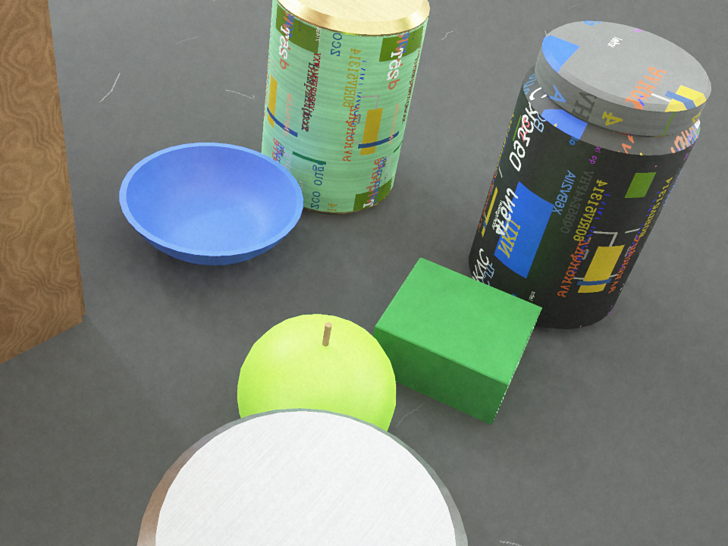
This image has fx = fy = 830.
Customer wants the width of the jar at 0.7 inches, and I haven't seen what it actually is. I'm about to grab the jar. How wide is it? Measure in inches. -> 2.9
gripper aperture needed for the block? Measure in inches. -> 2.3
